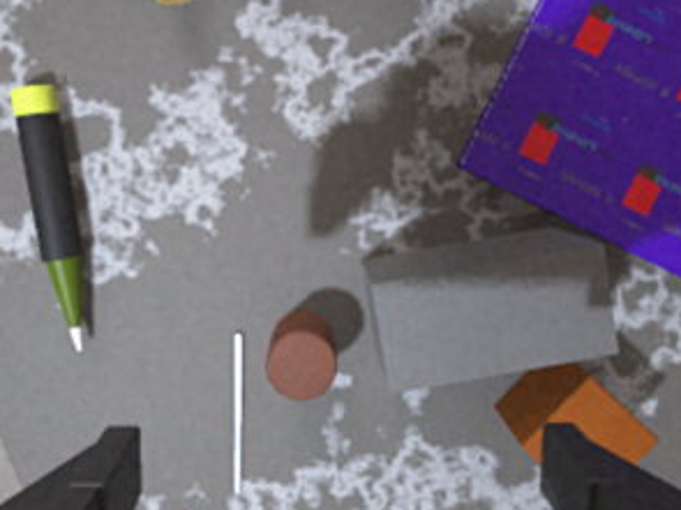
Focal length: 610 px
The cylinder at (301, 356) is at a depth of 0.27 m.
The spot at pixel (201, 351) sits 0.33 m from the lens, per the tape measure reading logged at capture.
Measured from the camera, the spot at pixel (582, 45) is 0.3 m away.
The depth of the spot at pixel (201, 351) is 0.33 m.
